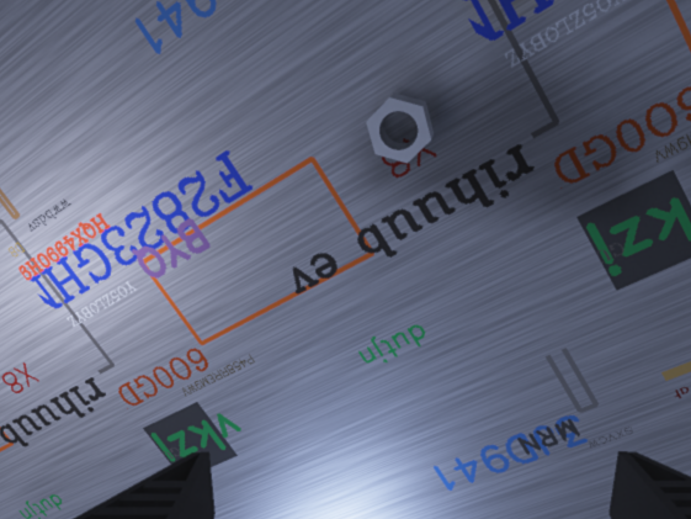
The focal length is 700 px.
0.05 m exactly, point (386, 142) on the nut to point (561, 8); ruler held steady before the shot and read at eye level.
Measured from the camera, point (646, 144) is 0.17 m away.
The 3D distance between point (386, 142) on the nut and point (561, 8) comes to 0.05 m.
